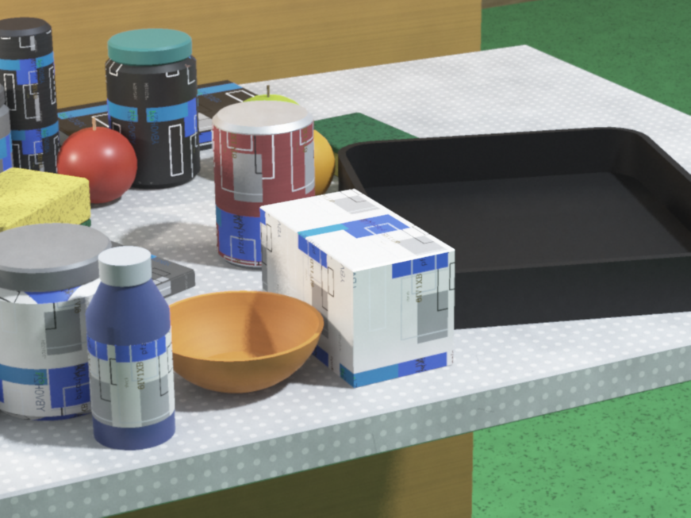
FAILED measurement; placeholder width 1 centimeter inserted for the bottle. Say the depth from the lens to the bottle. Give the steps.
True size ≈ 4.8 cm
Edges: (88, 350), (171, 346)
Size in the image = √((171 - 88)² + (350 - 346)²) = 83 px
Focal length ≈ 1750 px
Distance = focal length · true size / size in the image = 1750 · 4.8 / 83 = 101.2 cm
